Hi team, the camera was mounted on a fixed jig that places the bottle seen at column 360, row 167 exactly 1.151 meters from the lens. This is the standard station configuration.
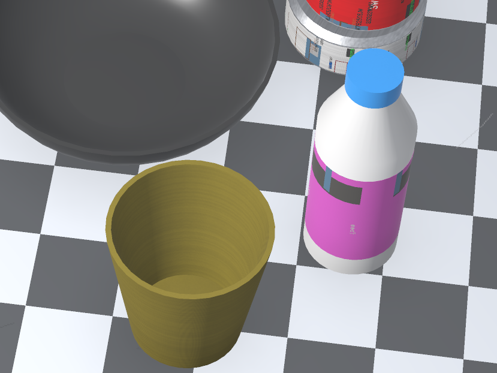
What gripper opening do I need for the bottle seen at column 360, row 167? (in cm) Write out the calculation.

Depth = 115.1 cm (as stated)
Edges: (312, 154), (410, 167)
Size in the image = sqrt((410 - 312)**2 + (167 - 154)**2) = 99 px
Focal length ~ 2130 px
Actual size = depth * size in the image / focal length = 115.1 * 99 / 2130 = 5.3 cm
